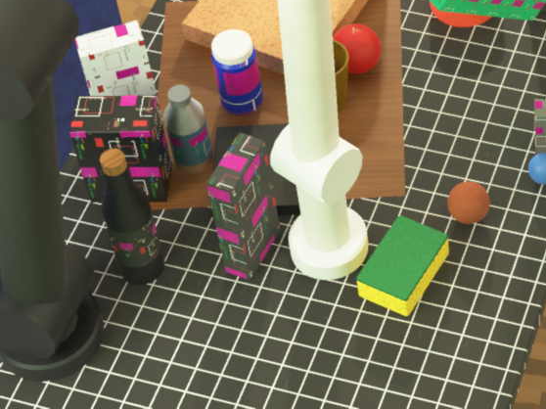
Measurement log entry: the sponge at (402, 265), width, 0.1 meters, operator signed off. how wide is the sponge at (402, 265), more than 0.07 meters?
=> yes
